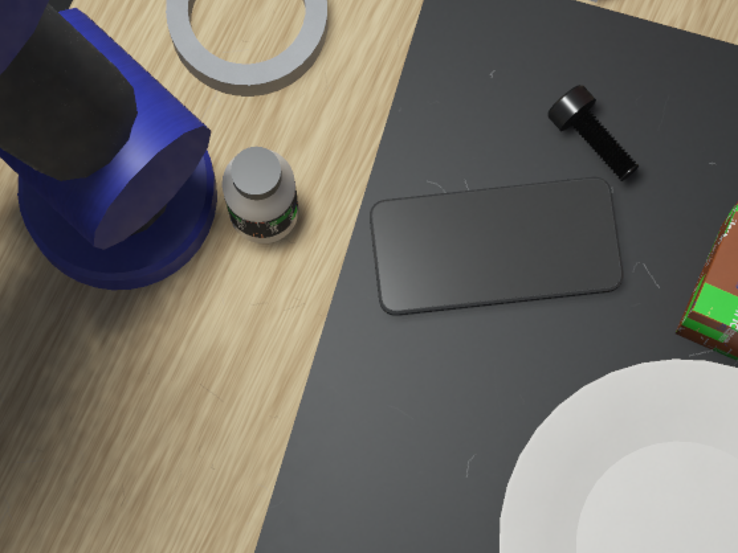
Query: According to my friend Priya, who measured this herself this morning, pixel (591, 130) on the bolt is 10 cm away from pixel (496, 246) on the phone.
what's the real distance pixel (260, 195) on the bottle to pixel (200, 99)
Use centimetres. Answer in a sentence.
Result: The straight-line distance between pixel (260, 195) on the bottle and pixel (200, 99) is 14 cm.
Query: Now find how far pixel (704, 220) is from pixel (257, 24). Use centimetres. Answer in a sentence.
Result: The straight-line distance between pixel (257, 24) and pixel (704, 220) is 33 cm.
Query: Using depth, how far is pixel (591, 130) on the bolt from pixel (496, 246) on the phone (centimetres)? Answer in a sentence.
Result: Pixel (591, 130) on the bolt and pixel (496, 246) on the phone are 10 cm apart.
